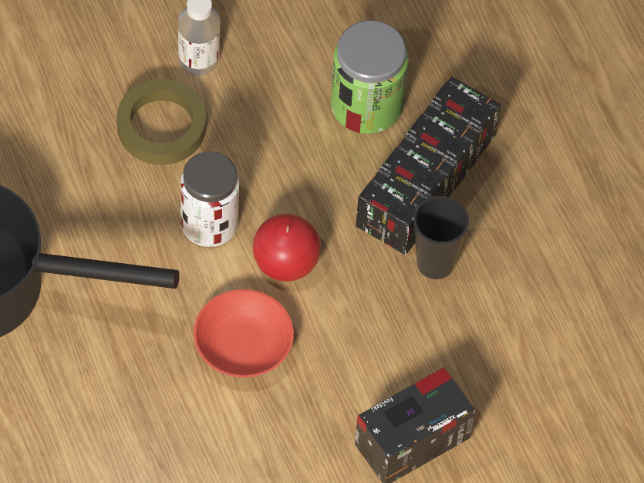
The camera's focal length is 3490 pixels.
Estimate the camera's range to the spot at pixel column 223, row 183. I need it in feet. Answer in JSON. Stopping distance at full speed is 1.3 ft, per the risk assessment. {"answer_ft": 13.4}
